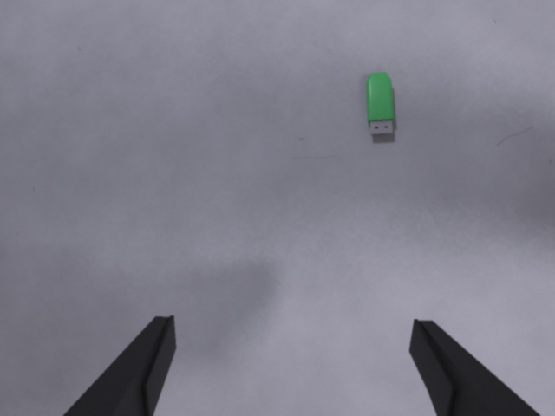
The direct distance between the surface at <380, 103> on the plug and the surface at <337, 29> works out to 7 centimetres.
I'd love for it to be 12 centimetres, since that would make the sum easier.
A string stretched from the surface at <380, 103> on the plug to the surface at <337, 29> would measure 7 centimetres.
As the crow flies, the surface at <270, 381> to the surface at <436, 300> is 12 centimetres.
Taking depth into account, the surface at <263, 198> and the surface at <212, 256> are 5 centimetres apart.
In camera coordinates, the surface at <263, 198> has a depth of 28 centimetres.
